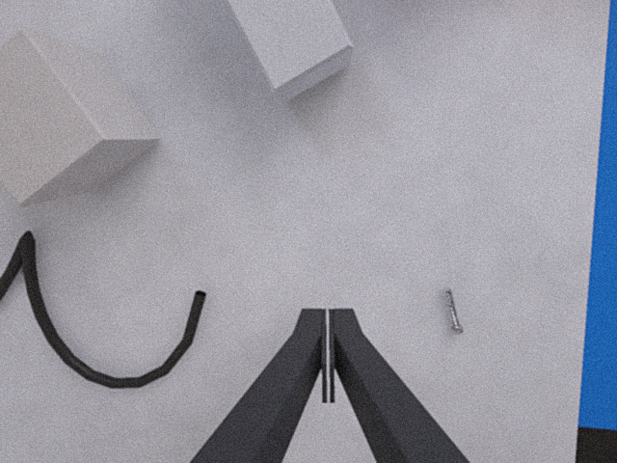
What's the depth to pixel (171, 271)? That's 19.9 cm.
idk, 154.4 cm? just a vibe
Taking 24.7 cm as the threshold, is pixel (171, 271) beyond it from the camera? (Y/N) N
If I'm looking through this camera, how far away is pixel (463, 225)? Somewhere near 18.5 cm.
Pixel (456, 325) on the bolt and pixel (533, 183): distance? About 7.8 cm.
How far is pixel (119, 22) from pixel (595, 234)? Approximately 24.5 cm.
